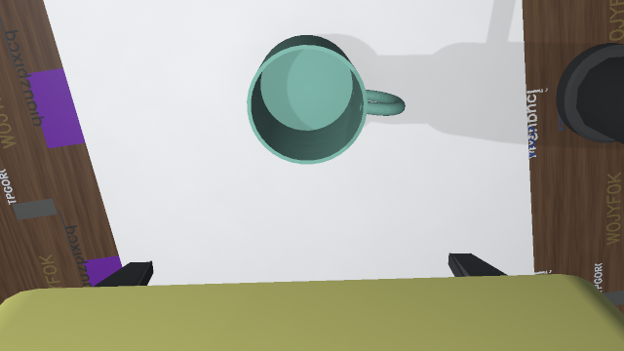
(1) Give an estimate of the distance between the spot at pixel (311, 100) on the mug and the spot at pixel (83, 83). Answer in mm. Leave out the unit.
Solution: 211
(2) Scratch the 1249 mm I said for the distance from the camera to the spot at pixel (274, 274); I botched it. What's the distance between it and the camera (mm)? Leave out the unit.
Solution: 581
